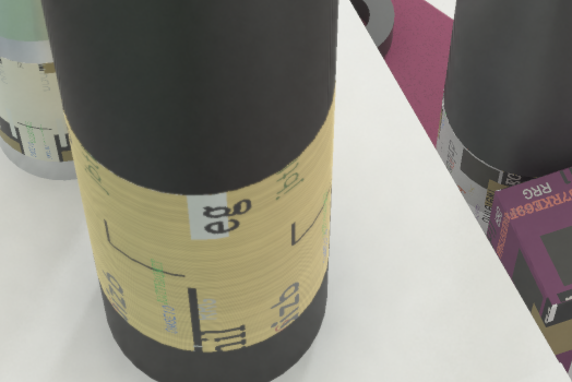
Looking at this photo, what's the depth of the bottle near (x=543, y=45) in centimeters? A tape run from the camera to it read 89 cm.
89 centimetres

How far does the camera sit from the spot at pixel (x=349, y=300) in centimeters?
80.7 centimetres

